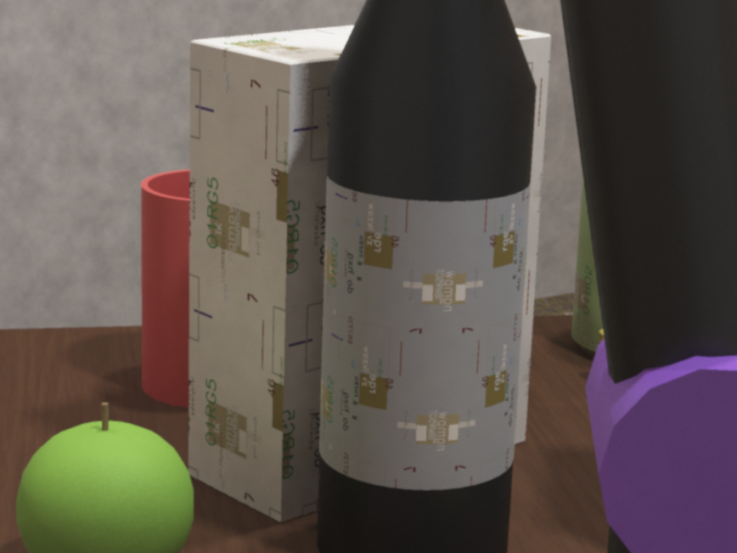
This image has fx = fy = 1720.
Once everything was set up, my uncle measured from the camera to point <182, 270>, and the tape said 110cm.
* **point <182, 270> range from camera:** 110cm
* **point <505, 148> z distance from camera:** 83.6cm
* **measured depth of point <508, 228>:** 85.1cm
